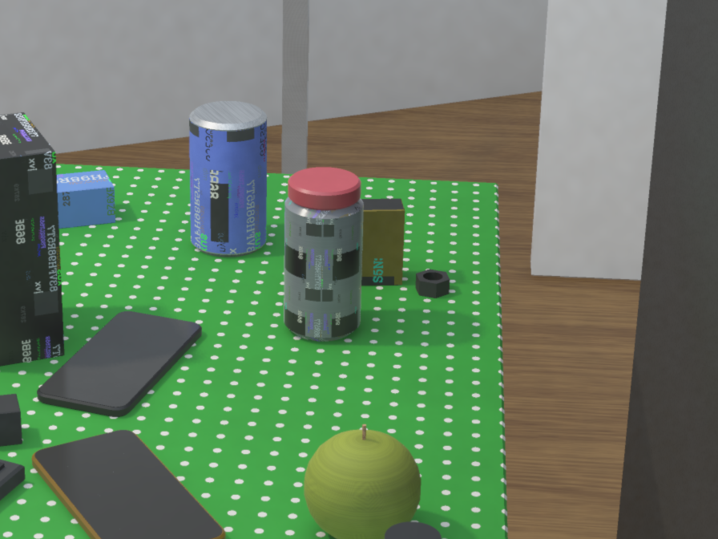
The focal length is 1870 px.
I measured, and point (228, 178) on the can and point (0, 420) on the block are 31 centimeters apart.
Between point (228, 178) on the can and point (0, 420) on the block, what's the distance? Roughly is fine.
31 centimeters
